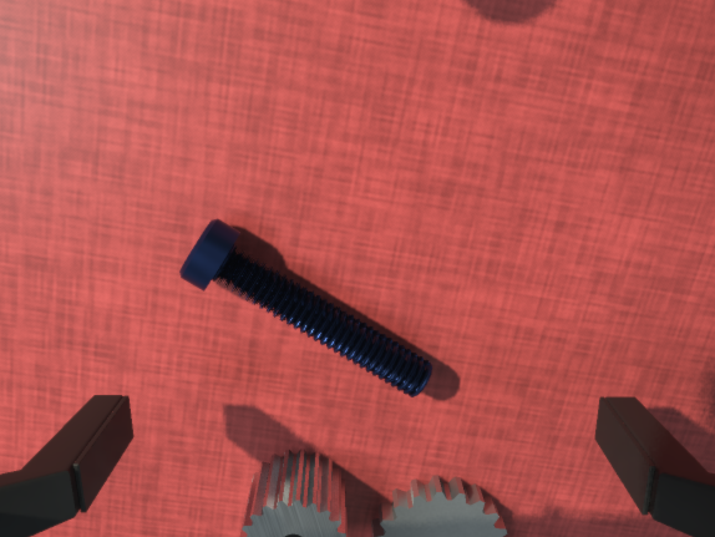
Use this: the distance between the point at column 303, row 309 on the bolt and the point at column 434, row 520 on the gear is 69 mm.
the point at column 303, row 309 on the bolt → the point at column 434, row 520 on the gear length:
69 mm
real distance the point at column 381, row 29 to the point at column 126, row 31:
54 mm
